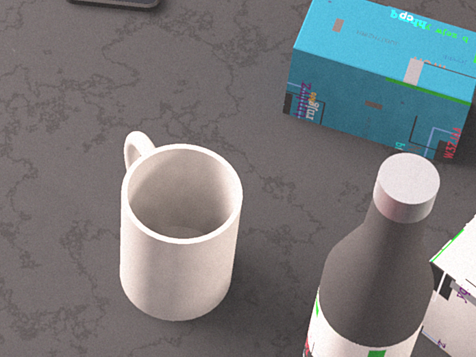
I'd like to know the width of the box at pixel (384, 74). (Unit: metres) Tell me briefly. It's about 0.123 m across.
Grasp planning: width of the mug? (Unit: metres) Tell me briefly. I'd say 0.068 m.
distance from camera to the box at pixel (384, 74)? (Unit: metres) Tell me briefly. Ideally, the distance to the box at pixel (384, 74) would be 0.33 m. The camera is 0.919 m from the box at pixel (384, 74).
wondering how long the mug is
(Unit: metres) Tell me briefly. Maybe 0.113 m.
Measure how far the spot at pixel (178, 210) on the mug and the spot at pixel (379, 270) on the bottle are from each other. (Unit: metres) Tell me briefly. I get 0.223 m.
